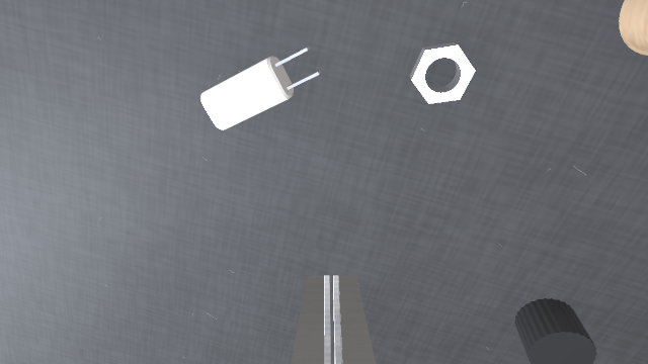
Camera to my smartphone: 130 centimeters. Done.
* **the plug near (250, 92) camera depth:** 19.2 centimeters
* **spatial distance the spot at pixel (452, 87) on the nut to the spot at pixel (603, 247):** 13.5 centimeters
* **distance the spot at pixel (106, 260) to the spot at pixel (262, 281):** 12.2 centimeters
